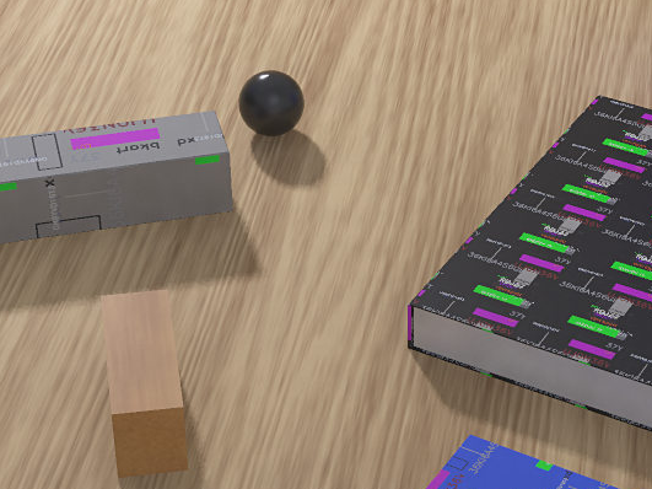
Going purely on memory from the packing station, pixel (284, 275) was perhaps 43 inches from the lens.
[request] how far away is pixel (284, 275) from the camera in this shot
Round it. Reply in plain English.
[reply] Pixel (284, 275) is at a depth of 44 inches.
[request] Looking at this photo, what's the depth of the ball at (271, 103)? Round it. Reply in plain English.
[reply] Measured from the camera, the ball at (271, 103) is 47 inches away.
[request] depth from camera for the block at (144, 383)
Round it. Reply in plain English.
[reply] Along the camera's viewing axis, the block at (144, 383) is 39 inches out.
